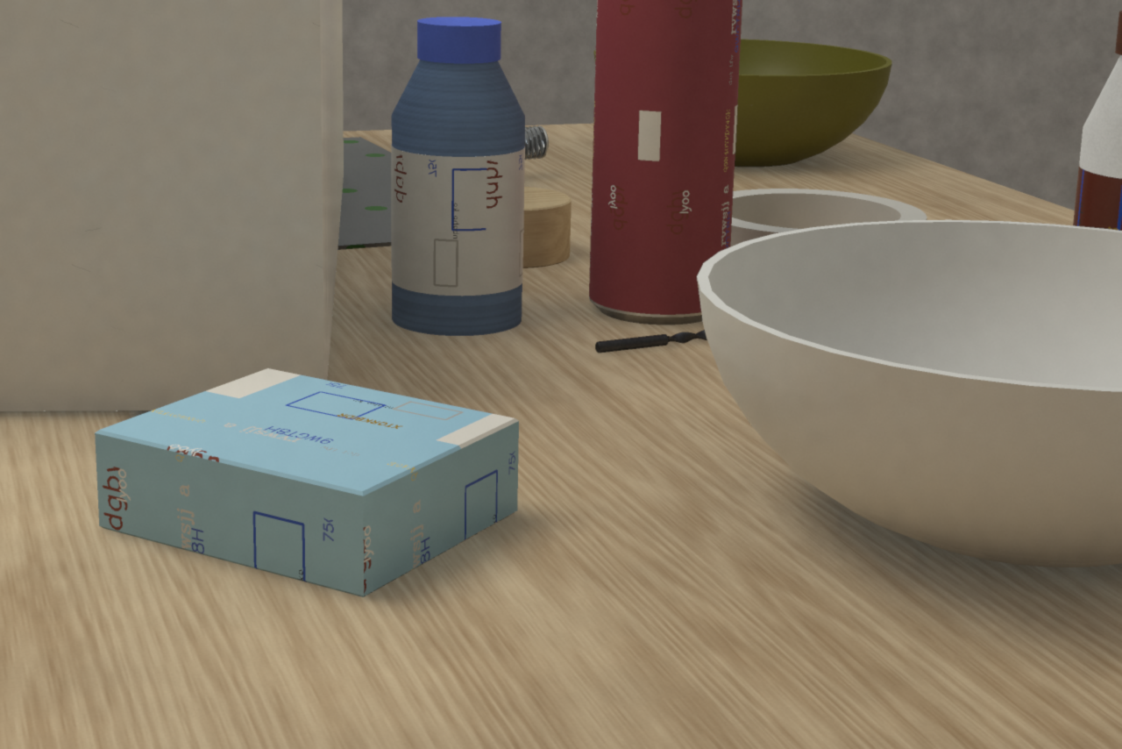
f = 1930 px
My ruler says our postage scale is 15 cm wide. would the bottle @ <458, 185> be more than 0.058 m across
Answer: no
